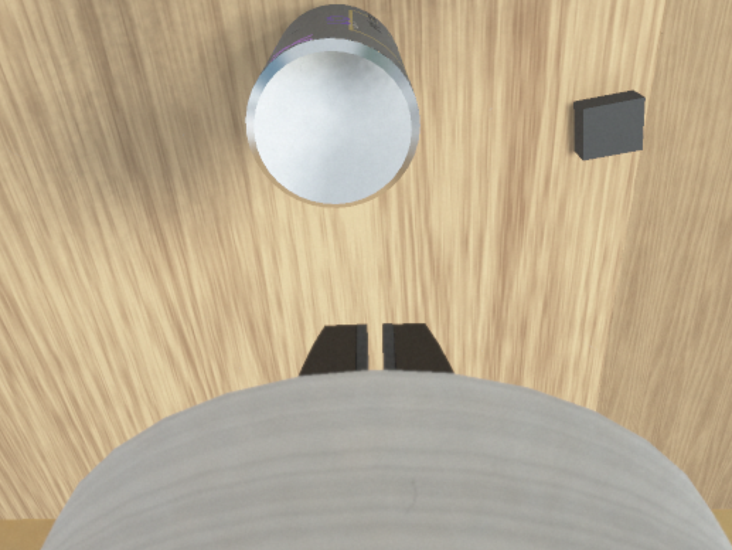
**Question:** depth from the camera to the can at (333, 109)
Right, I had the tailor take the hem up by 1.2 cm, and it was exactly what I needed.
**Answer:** I'd estimate 23.4 cm.

